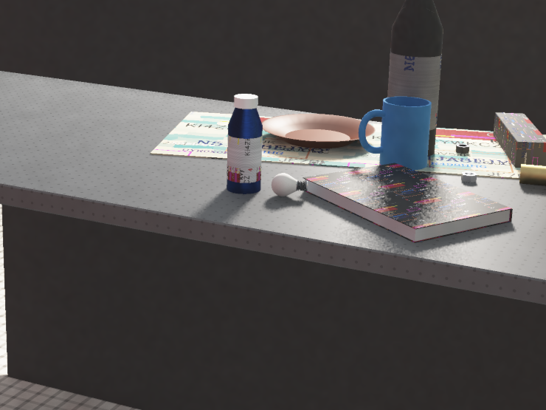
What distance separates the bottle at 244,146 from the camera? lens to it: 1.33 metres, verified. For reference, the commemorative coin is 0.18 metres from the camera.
1.33 metres
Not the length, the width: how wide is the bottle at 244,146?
0.04 metres
